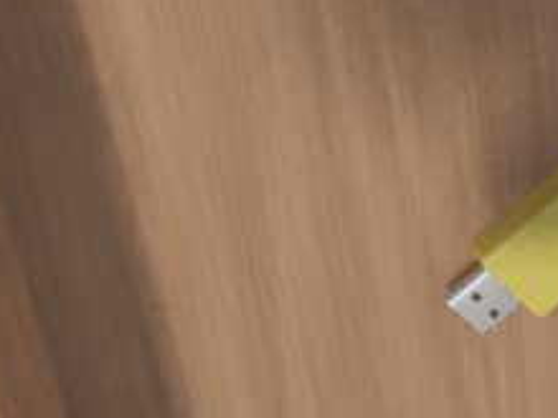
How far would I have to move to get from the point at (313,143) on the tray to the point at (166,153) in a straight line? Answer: 18 mm
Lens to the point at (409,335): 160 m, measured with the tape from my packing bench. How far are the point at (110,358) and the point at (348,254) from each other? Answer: 35 mm
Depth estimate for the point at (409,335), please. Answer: About 163 mm, going by the photo. Is 160 m a typo?
